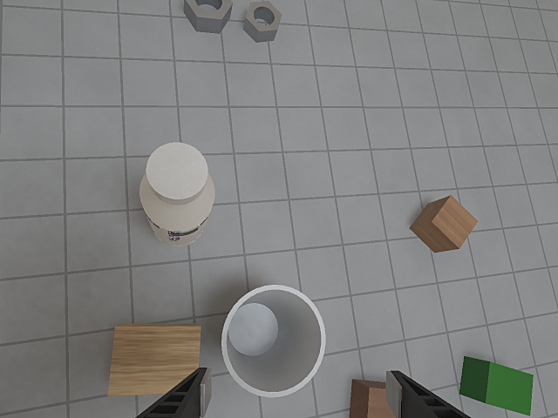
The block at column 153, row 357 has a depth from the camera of 0.27 m.
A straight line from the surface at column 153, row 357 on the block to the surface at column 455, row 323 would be 0.27 m long.
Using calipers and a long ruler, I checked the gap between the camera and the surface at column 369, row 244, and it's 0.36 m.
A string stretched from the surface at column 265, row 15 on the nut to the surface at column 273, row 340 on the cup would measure 0.31 m.
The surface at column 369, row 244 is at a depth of 0.36 m.
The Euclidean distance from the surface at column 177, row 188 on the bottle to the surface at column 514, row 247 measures 0.37 m.
